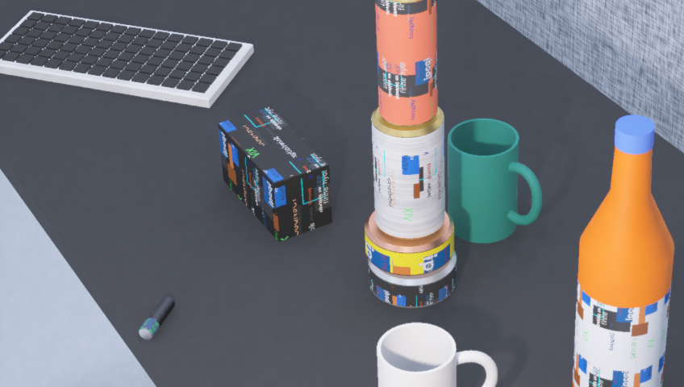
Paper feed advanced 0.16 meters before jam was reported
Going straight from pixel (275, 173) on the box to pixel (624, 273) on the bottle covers 0.45 meters.
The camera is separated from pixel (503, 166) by 1.64 meters.
